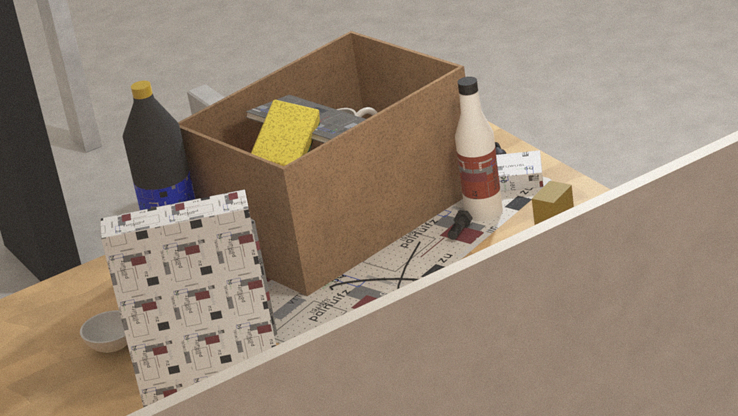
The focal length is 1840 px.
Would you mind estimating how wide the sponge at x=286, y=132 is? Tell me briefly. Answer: The true width of the sponge at x=286, y=132 is 0.08 m.
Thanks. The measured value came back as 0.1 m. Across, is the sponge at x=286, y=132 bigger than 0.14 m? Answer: no
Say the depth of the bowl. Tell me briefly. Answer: Along the camera's viewing axis, the bowl is 3.39 m out.
